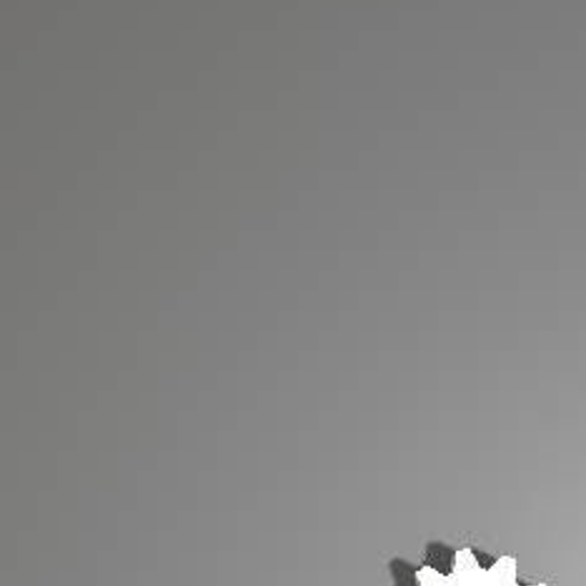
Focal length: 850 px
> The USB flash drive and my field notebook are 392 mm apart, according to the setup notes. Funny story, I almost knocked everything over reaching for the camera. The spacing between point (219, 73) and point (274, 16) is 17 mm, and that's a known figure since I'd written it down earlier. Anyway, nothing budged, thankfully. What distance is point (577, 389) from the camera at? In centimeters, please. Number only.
14.8
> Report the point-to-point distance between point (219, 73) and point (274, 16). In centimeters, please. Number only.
1.7
